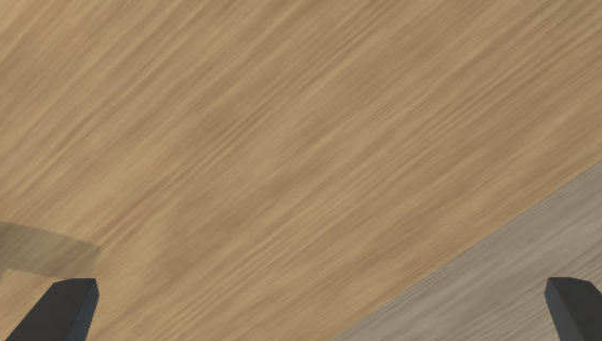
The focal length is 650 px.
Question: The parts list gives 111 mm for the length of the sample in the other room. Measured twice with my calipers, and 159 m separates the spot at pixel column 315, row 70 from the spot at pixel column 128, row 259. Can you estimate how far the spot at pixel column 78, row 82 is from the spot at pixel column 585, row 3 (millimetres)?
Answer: about 251 mm

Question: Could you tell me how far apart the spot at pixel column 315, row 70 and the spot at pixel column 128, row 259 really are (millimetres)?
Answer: That 159 m doesn't fit this picture. I'd estimate 159 mm.

